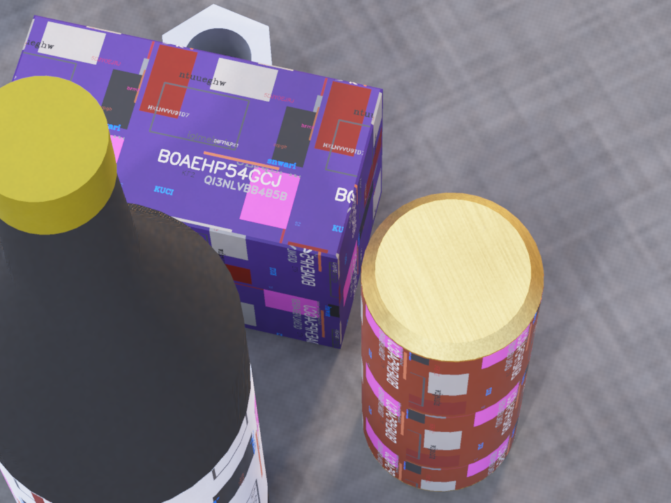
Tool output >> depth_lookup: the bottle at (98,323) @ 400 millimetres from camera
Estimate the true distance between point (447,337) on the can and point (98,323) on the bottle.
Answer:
The Euclidean distance from point (447,337) on the can to point (98,323) on the bottle measures 104 millimetres.
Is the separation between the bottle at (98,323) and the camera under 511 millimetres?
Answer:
Yes.
